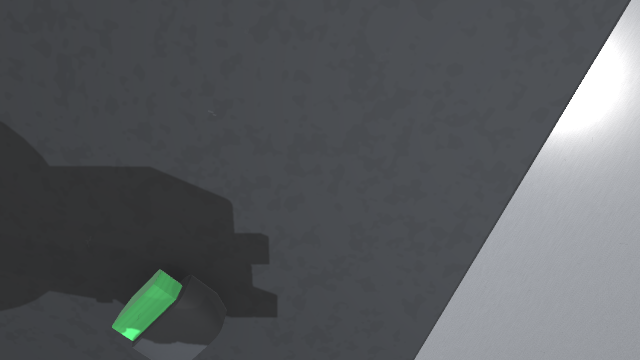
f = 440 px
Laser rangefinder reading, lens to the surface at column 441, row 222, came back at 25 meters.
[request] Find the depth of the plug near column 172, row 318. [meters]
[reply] ~0.131 meters
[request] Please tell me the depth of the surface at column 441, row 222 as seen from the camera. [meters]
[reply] It looks closer to 0.137 meters, so I'd double-check that 25 meters.
